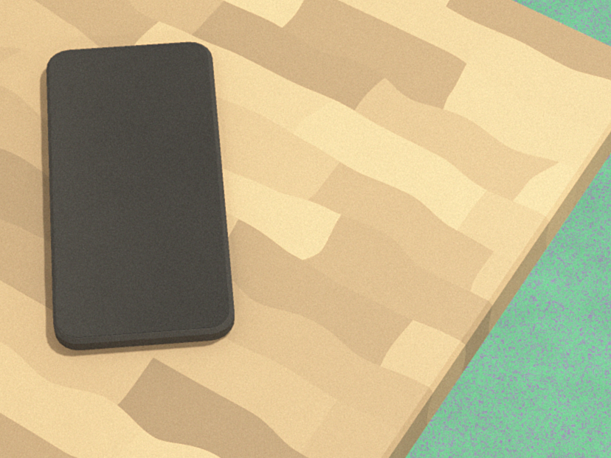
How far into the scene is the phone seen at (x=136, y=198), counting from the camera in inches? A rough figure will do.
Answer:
The phone seen at (x=136, y=198) sits about 32 inches away.
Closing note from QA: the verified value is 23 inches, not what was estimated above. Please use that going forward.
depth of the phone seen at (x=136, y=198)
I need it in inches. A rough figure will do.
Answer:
23 inches.
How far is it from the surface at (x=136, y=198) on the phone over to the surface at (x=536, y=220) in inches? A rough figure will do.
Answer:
5 inches
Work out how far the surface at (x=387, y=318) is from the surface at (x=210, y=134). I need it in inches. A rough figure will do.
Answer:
I get 3 inches.
